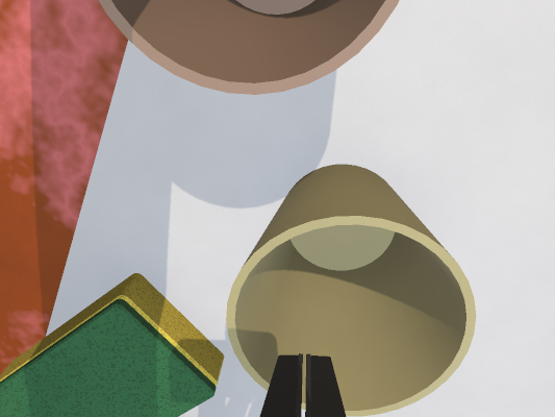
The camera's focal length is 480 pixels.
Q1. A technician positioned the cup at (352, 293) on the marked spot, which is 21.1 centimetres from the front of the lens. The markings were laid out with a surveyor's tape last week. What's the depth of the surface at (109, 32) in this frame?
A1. The camera is 19.2 centimetres from the surface at (109, 32).

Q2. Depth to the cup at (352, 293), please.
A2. The camera is 21.1 centimetres from the cup at (352, 293).

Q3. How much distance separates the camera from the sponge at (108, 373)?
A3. 23.2 centimetres from the camera.

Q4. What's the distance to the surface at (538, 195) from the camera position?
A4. It's 20.4 centimetres away.

